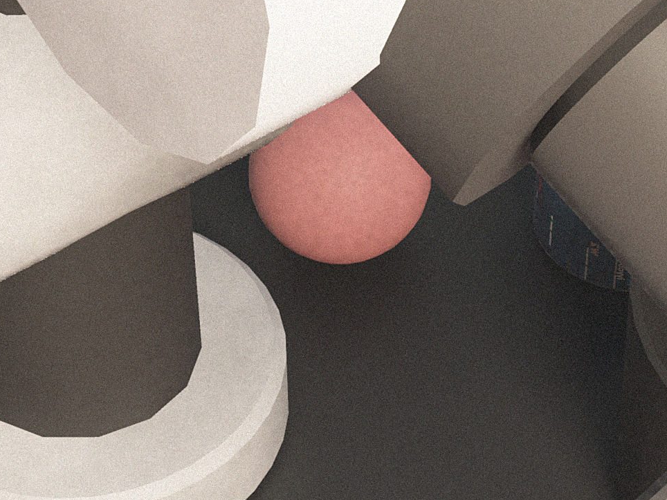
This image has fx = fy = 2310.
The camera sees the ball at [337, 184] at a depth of 0.808 meters.
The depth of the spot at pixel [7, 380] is 0.739 meters.
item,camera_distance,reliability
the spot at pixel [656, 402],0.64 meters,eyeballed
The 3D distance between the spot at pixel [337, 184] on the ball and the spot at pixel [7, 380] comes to 0.142 meters.
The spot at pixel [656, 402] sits 0.695 meters from the camera.
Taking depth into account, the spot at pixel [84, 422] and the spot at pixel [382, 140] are 0.152 meters apart.
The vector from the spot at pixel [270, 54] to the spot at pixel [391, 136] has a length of 0.476 meters.
